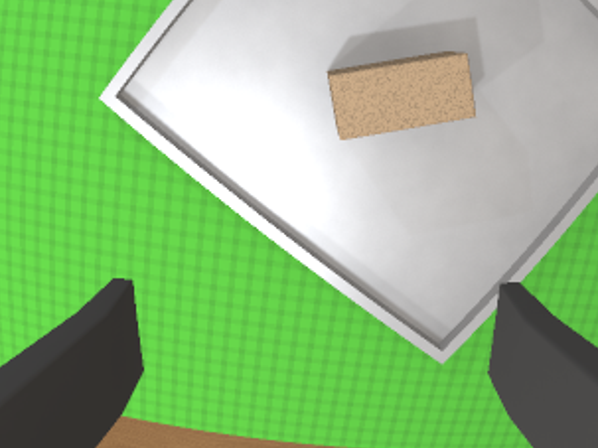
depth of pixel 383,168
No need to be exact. 38 cm
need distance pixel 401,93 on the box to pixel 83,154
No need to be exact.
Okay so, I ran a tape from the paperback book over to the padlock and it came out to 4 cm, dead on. 22 cm
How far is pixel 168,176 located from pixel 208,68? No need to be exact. 8 cm
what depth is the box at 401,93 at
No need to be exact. 32 cm
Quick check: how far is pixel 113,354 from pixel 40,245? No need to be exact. 34 cm
